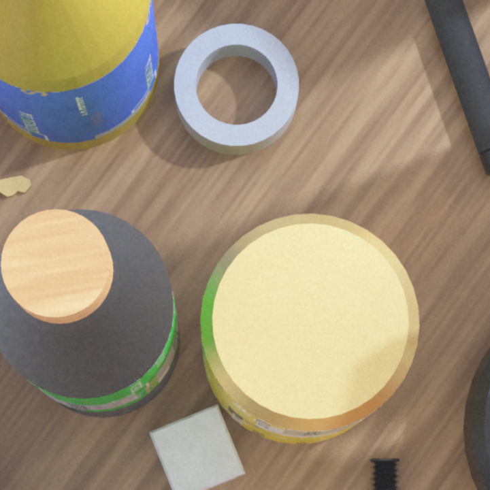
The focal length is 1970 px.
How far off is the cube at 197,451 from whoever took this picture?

73.8 cm

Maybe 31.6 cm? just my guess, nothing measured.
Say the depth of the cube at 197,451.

73.8 cm

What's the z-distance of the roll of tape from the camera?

77.2 cm

